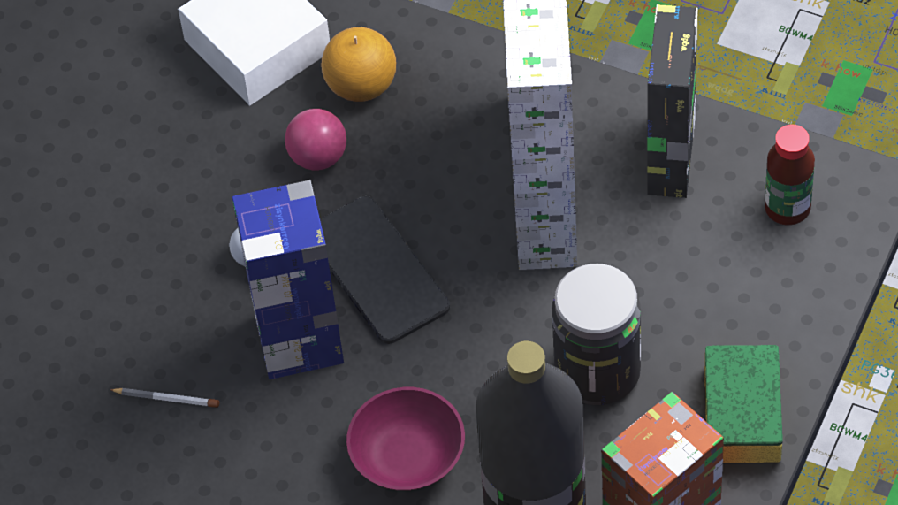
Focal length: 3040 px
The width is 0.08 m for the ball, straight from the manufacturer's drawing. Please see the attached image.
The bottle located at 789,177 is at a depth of 3.9 m.
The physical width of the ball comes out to 0.08 m.
